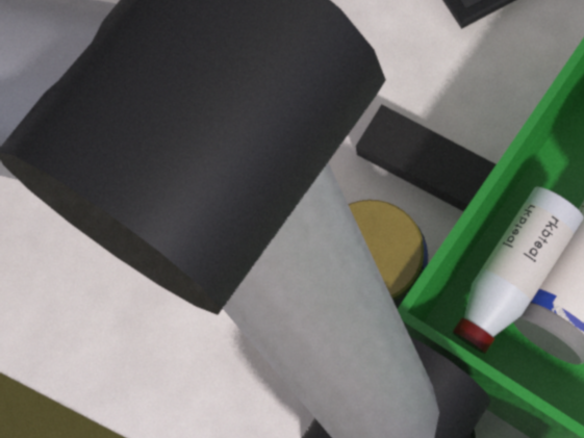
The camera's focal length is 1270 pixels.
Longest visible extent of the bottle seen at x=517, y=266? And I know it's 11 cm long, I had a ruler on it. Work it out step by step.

Real span = 11.0 cm (given)
Answer: 11.0 cm
